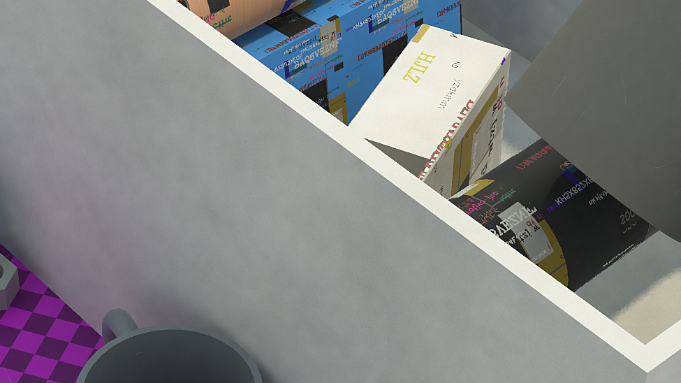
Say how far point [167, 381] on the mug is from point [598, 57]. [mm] 233 mm
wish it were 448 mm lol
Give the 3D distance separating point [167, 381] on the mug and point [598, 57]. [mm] 233 mm
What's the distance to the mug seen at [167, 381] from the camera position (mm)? 814 mm
